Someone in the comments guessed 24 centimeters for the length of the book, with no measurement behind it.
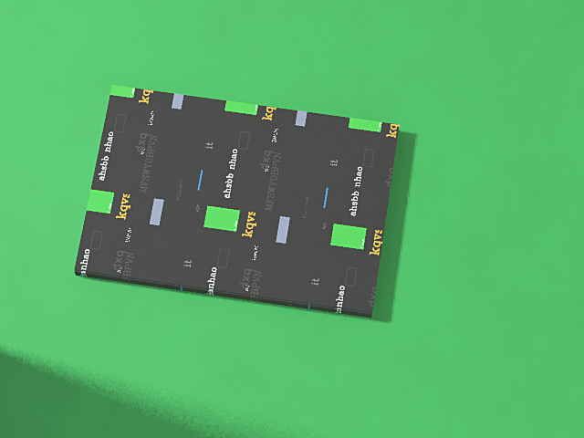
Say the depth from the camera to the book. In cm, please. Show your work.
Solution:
Real span: about 19.6 cm
Edge pixels: (93, 179), (385, 221)
Apparent span = sqrt((385 - 93)^2 + (221 - 179)^2) = 295 px
Focal length: about 1780 px
Distance = focal length * real span / apparent span = 1780 * 19.6 / 295 = 118.3 cm
